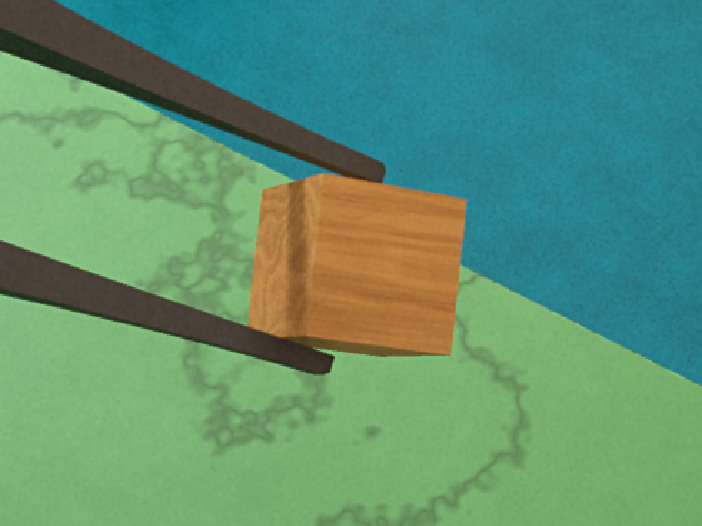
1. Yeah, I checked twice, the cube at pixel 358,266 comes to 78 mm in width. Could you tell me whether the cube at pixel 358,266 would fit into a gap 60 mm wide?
No
